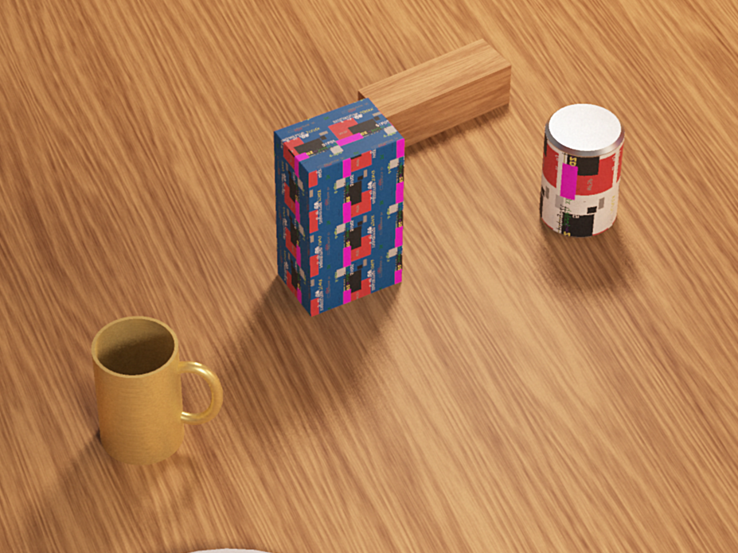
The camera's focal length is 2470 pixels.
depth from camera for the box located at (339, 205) 2.19 m
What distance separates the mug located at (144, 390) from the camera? 2.07 m
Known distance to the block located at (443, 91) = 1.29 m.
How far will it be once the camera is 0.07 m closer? 1.22 m
